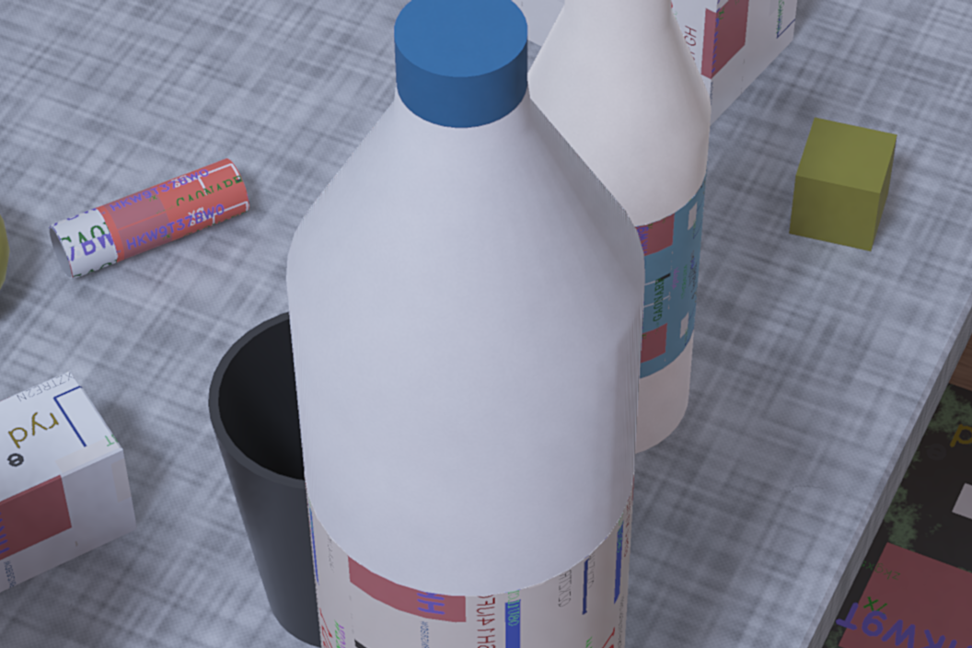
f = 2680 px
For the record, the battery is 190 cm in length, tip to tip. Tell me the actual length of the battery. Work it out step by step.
190 cm can't be right, so I'll go by the picture.
Depth ≈ 96.2 cm
Edge pixels: (56, 254), (242, 182)
Size in the image = √((242 − 56)² + (254 − 182)²) = 199 px
Real size = depth × size in the image / focal length = 96.2 × 199 / 2680 = 7.1 cm
